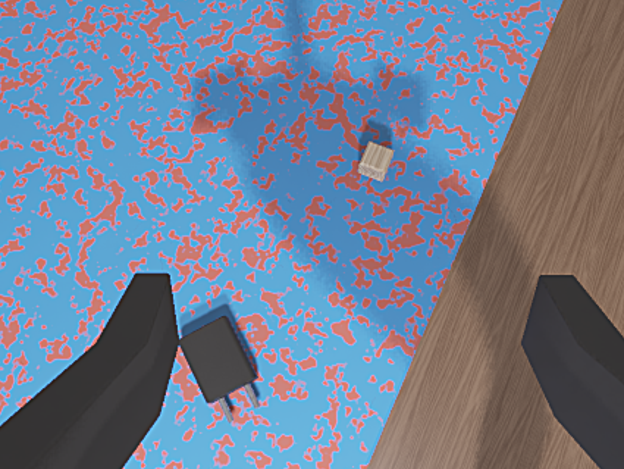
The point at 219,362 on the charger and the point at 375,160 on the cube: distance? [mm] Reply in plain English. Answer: Around 174 mm, point to point.
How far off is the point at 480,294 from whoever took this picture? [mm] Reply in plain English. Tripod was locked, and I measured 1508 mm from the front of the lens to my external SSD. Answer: Approximately 1294 mm.
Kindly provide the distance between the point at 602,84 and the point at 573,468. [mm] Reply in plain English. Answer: Straight line: 881 mm.
